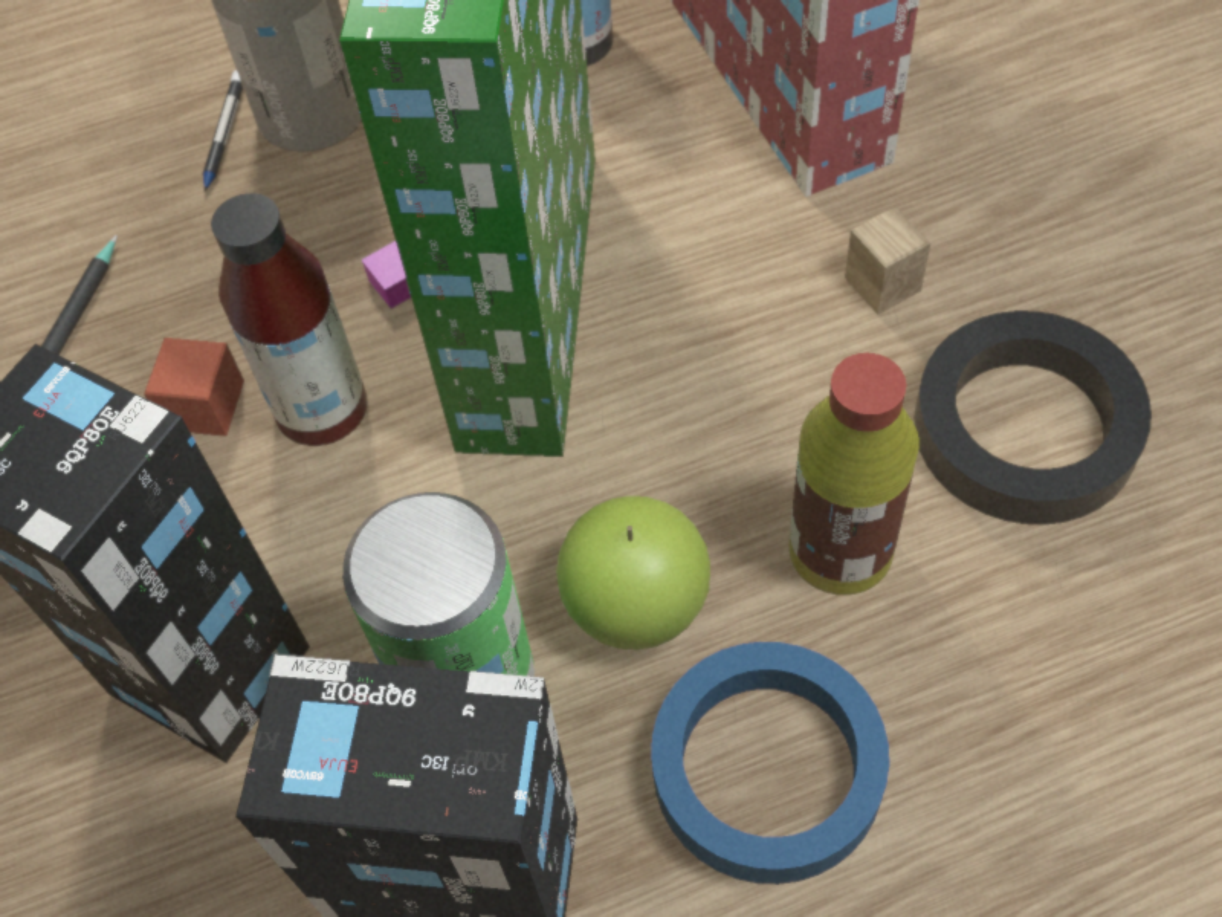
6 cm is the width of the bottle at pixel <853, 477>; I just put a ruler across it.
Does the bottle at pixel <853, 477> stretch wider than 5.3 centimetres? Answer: Yes.
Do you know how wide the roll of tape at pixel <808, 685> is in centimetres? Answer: 12.8
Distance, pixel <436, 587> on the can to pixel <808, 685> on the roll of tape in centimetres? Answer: 23.4
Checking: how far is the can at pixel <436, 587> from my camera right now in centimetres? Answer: 74.2
